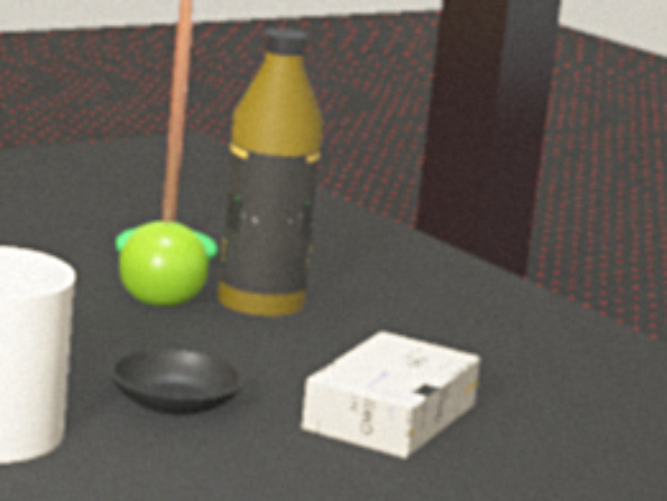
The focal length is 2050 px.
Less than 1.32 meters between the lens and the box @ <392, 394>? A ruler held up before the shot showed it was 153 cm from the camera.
no

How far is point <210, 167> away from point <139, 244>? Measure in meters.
0.49 meters

